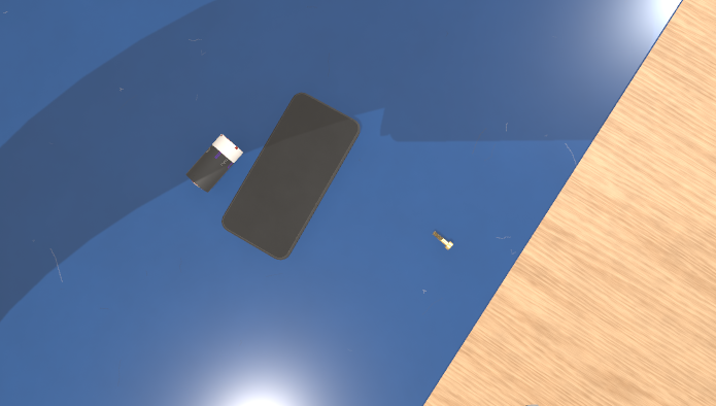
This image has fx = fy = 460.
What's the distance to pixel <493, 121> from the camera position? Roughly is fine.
17 inches
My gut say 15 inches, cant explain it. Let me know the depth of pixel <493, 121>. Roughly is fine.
17 inches
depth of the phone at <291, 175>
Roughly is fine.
17 inches
